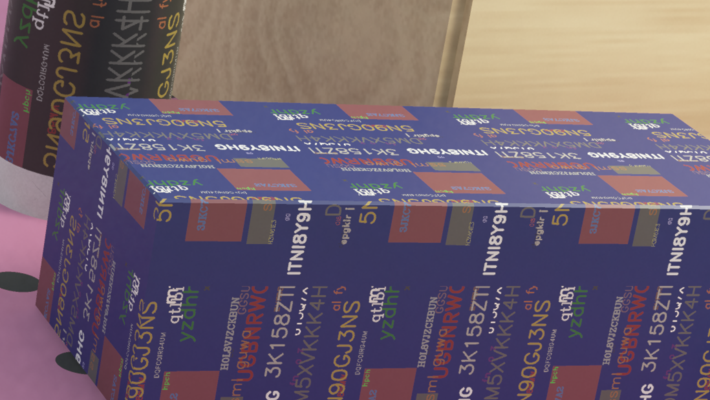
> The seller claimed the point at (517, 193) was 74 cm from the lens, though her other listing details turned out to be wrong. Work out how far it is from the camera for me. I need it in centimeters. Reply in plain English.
That's 83.8 cm.
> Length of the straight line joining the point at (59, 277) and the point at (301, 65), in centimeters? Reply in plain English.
roughly 18.7 cm
